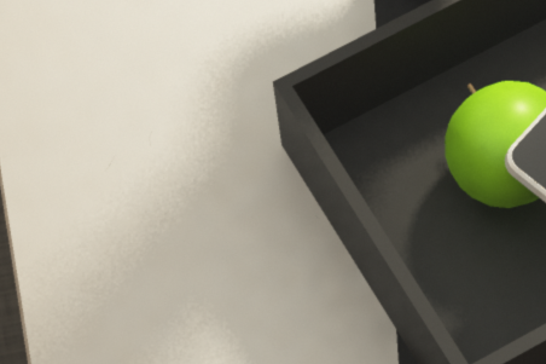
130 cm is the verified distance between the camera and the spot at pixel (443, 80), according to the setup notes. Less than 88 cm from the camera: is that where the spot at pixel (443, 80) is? no
